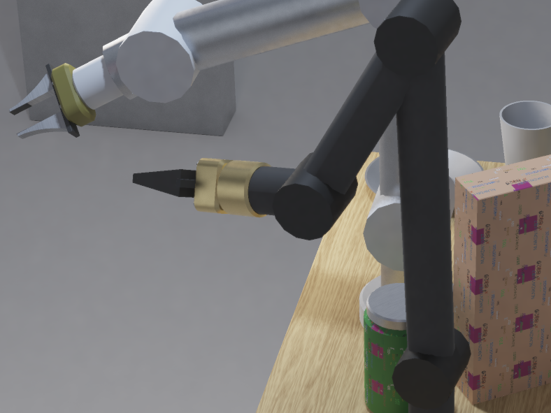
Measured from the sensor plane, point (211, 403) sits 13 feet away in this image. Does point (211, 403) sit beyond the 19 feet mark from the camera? no
